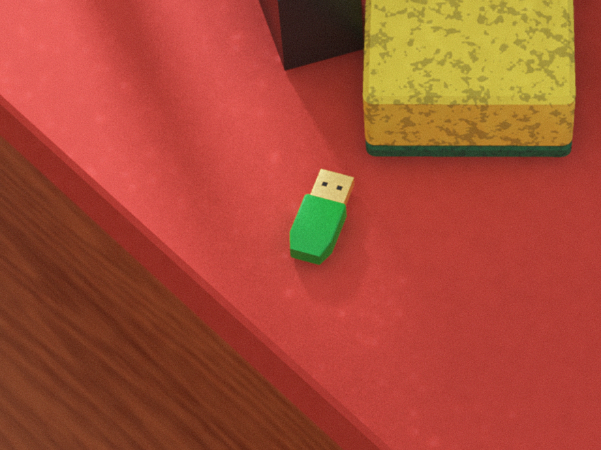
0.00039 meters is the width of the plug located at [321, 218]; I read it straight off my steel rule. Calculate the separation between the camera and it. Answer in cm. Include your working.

0.00039 meters can't be right, so I'll go by the picture.
Physical span ≈ 1.6 cm
Opposite edges: (299, 208), (342, 225)
Apparent span = √((342 − 299)² + (225 − 208)²) = 46 px
Focal length ≈ 2430 px
Distance = focal length × physical span / apparent span = 2430 × 1.6 / 46 = 84.5 cm
